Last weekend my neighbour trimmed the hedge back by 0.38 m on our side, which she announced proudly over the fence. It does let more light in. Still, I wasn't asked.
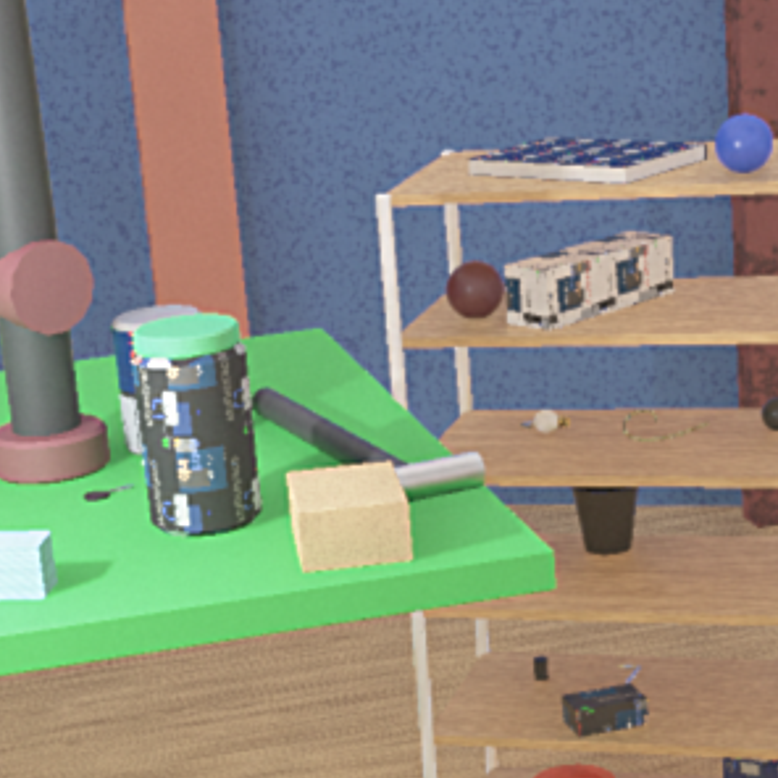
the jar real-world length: 0.16 m
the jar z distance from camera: 1.67 m
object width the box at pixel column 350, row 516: 0.08 m
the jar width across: 0.08 m
